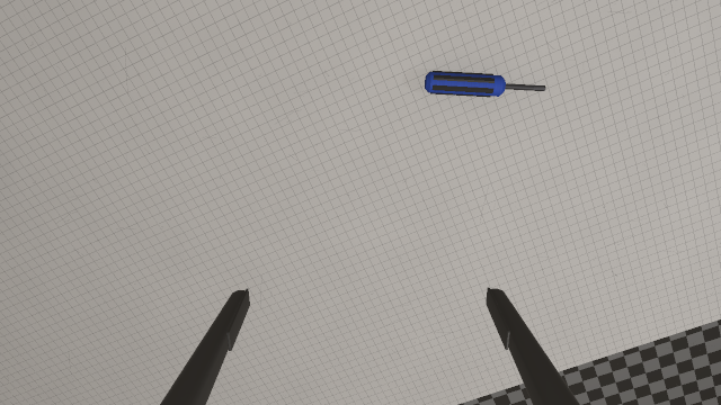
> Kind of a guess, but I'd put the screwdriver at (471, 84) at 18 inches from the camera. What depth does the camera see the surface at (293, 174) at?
17 inches.
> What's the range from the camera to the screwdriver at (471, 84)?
15 inches.
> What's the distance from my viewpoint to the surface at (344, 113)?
16 inches.
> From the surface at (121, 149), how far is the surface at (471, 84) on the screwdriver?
12 inches.
